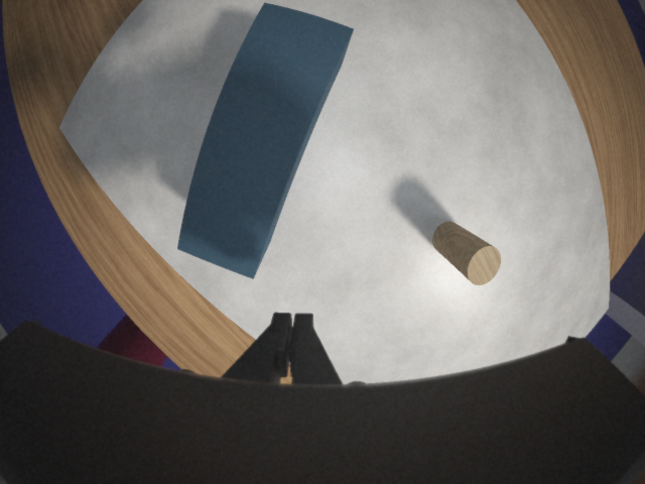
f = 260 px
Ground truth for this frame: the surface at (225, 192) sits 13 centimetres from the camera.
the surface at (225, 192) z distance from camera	13 centimetres
